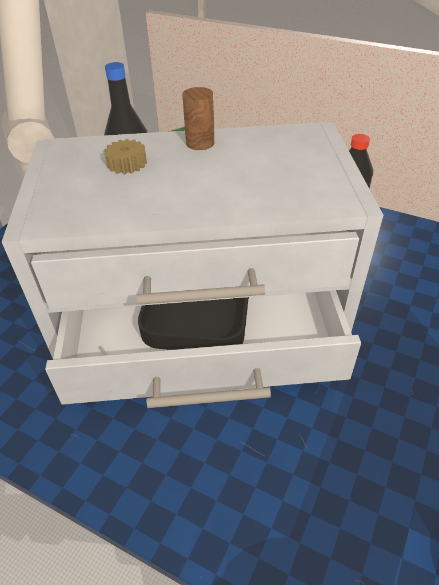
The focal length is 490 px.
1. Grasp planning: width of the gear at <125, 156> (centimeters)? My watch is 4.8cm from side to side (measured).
5cm, roughly.
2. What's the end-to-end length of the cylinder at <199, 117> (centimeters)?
Around 7cm, longest side.
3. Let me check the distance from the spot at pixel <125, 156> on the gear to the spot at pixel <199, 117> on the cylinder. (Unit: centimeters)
My estimate is 10cm.
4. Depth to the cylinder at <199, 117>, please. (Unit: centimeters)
Maybe 57cm.
